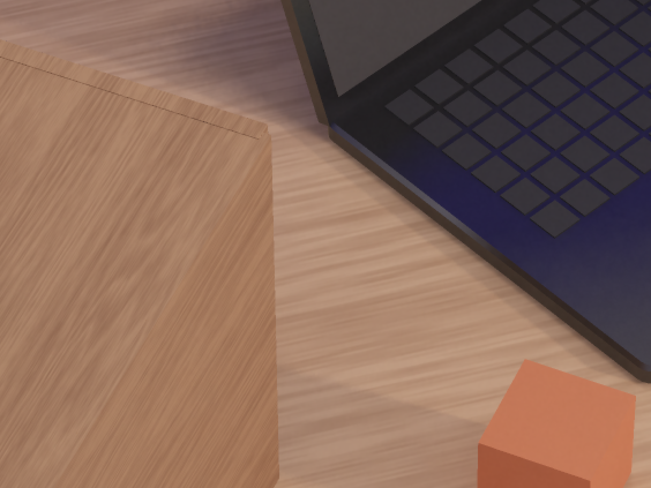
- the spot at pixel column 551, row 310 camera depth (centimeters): 219
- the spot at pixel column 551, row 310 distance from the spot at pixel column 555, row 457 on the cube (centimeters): 13
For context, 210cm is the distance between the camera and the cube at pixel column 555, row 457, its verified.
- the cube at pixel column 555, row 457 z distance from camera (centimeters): 210
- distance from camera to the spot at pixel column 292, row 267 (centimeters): 224
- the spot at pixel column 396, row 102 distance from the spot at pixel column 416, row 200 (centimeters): 6
